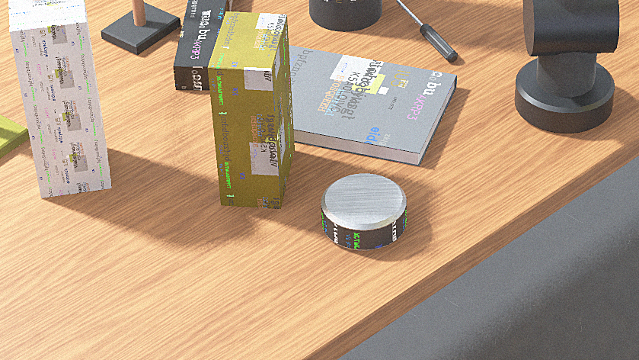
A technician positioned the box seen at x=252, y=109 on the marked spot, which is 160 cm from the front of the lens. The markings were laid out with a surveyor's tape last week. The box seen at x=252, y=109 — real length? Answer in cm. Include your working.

Distance from the camera ≈ 160.0 cm (given)
Edges: (245, 12), (256, 207)
Span in the image = √((256 − 245)² + (207 − 12)²) = 195 px
Focal length ≈ 1570 px
Real span = distance from the camera × span in the image / focal length = 160.0 × 195 / 1570 = 19.9 cm
